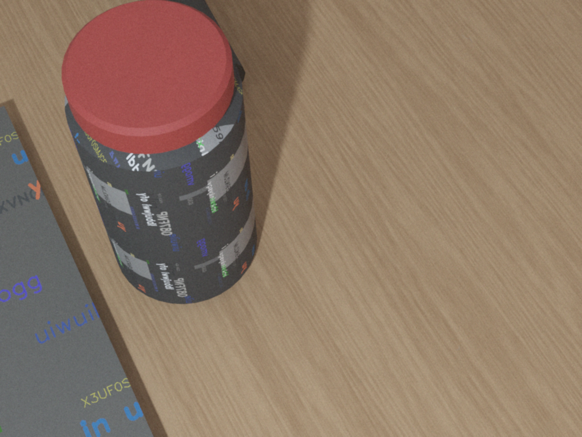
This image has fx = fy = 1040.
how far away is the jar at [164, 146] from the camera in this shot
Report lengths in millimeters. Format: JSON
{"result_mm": 360}
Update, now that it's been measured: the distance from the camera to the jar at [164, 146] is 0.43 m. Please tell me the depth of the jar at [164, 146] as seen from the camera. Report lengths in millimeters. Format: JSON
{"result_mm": 430}
